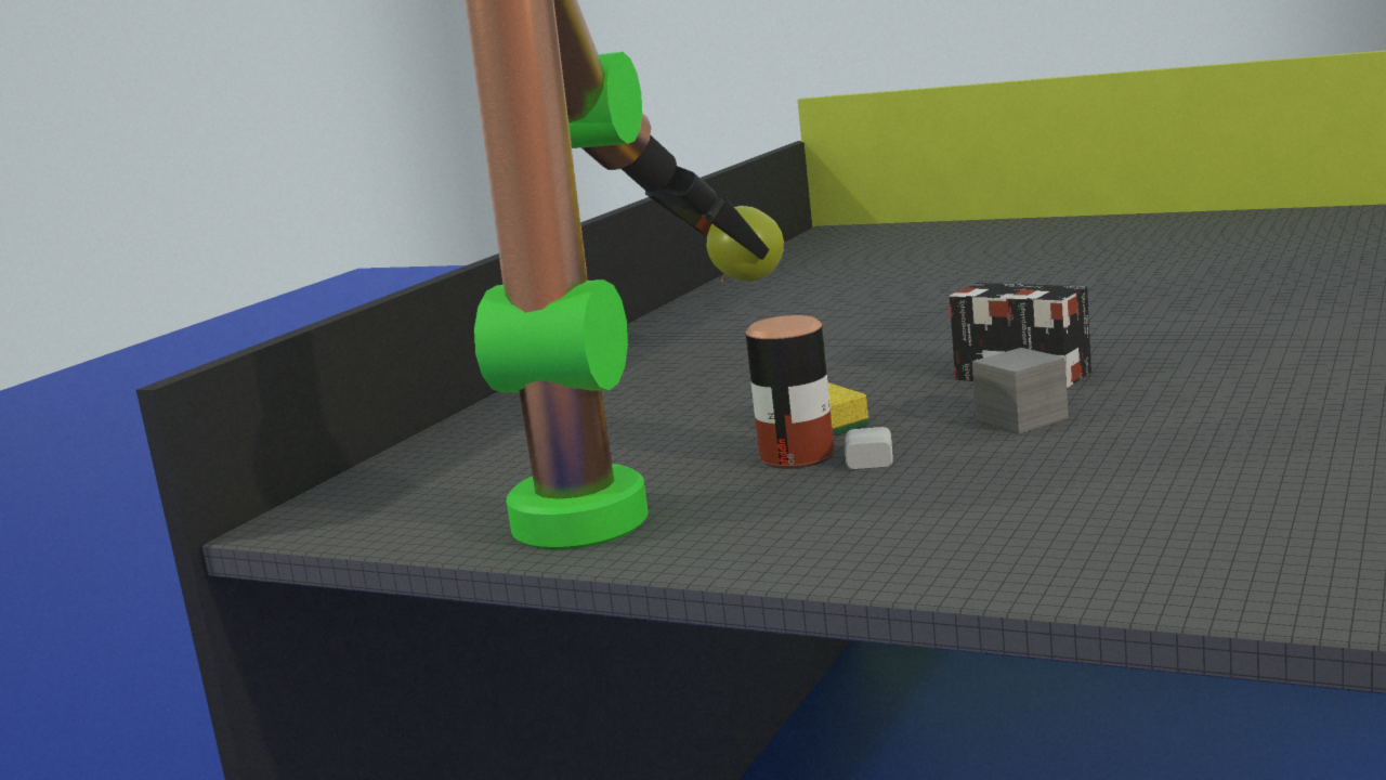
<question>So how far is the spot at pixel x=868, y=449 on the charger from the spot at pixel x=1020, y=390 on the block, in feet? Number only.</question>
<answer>0.5</answer>
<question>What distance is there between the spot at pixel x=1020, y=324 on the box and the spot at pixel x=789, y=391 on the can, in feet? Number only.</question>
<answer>1</answer>
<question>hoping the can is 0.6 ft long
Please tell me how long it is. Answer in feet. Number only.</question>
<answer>0.4</answer>
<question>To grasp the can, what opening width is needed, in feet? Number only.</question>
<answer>0.2</answer>
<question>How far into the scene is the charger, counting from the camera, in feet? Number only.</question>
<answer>4</answer>
